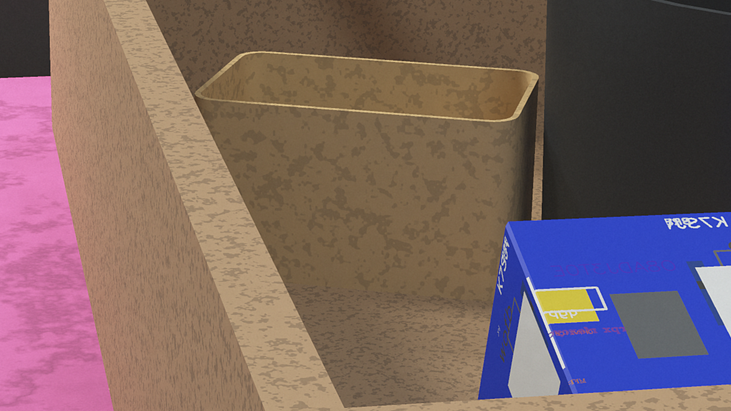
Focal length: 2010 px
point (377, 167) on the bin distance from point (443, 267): 41 mm
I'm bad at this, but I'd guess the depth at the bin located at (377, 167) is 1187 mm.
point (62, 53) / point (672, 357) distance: 400 mm
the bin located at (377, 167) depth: 668 mm
